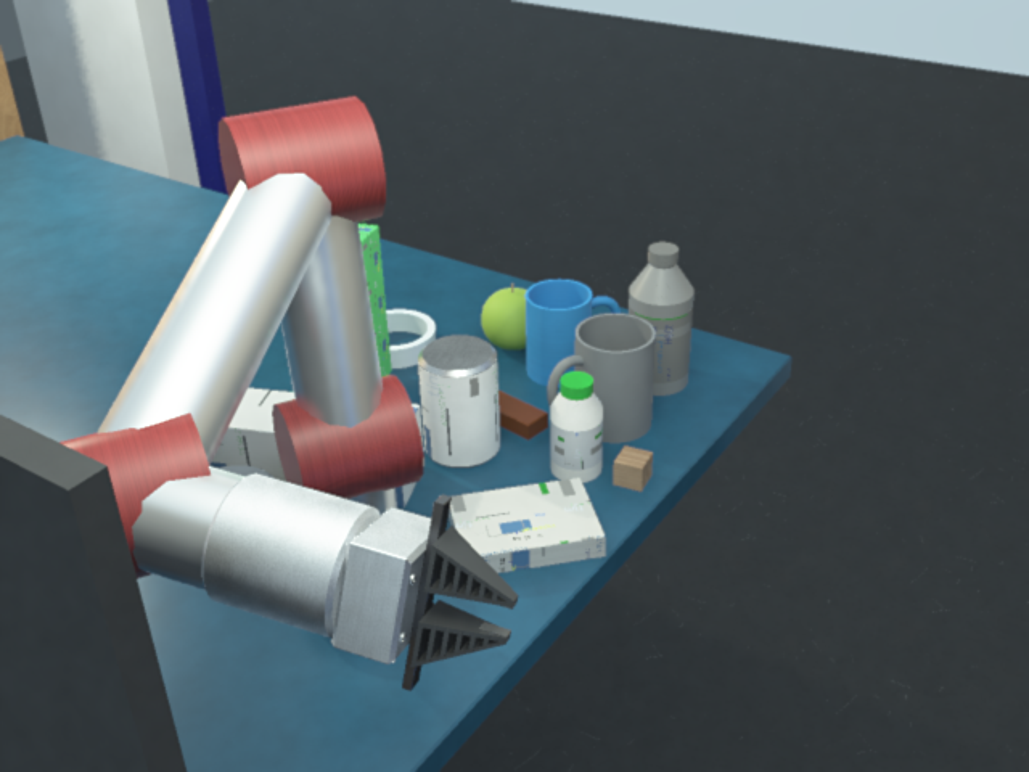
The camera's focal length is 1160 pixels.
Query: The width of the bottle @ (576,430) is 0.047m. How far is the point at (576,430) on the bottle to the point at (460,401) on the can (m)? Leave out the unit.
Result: 0.109
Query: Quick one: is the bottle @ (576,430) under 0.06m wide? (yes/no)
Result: Yes
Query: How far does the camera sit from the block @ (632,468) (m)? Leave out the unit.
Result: 1.062
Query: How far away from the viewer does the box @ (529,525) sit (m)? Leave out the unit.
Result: 0.999
